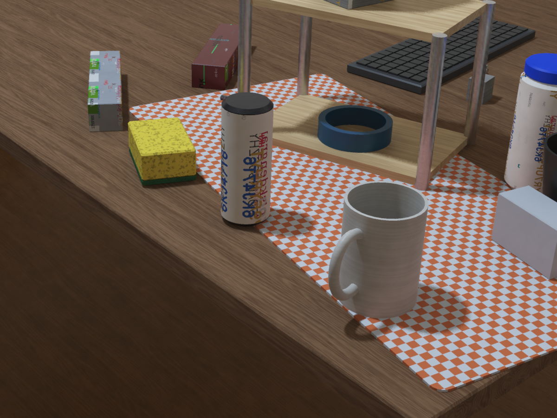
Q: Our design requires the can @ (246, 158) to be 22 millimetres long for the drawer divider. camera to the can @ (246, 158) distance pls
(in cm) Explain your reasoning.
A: Real size ≈ 14.0 cm
Opposite edges: (244, 226), (247, 92)
Apparent size = sqrt((247 - 244)^2 + (226 - 92)^2) = 134 px
Focal length ≈ 970 px
Depth = focal length * real size / apparent size = 970 * 14.0 / 134 = 101.3 cm
